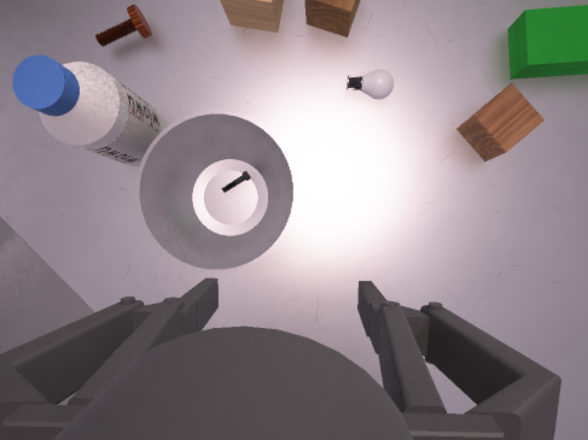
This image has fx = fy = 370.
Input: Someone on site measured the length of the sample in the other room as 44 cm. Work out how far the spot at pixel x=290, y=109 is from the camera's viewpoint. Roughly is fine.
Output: Looks like 32 cm.
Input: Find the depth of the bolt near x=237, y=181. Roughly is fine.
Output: It's roughly 31 cm from the lens.
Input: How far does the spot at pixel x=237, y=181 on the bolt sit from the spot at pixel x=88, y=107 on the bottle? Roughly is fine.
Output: Straight line: 11 cm.
